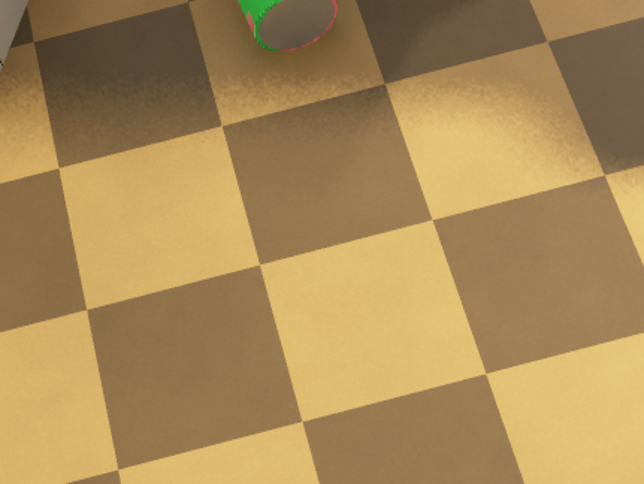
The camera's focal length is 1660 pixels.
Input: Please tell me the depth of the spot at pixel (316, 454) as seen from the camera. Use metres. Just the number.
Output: 0.425
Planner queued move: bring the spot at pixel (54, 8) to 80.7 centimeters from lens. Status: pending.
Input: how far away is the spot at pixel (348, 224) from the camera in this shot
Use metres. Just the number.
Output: 0.46
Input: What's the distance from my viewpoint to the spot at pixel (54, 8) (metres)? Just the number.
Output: 0.511
